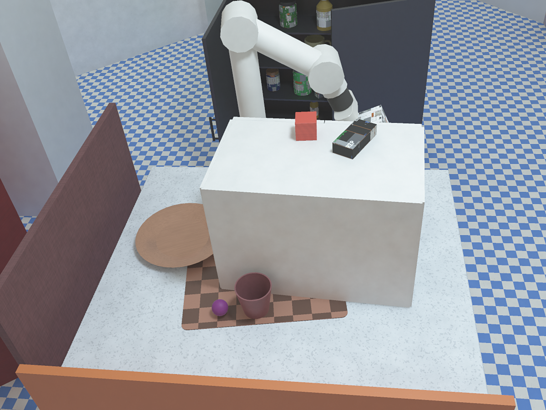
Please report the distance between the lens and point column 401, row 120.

255.4 centimetres

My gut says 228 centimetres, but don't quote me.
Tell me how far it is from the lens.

255.4 centimetres

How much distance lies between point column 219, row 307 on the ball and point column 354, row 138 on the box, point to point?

50.3 centimetres

